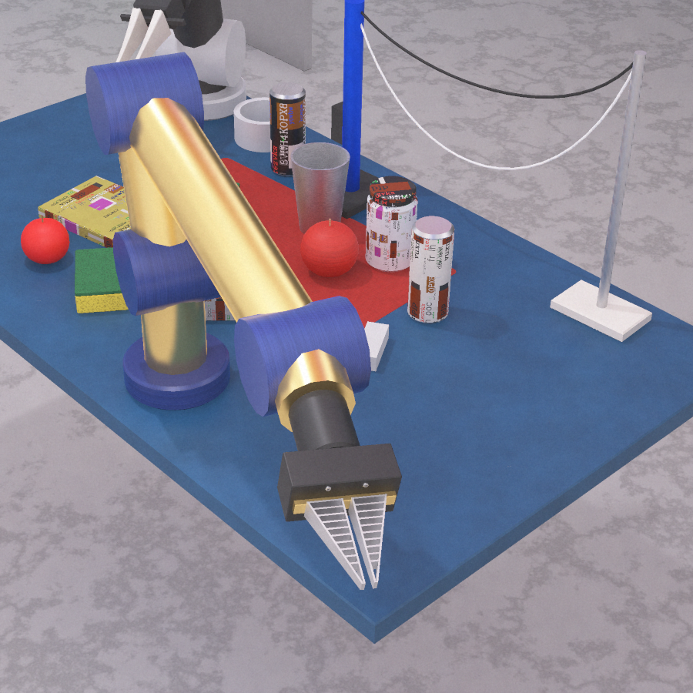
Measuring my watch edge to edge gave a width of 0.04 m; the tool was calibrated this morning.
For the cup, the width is 0.07 m.
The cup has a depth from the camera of 1.84 m.
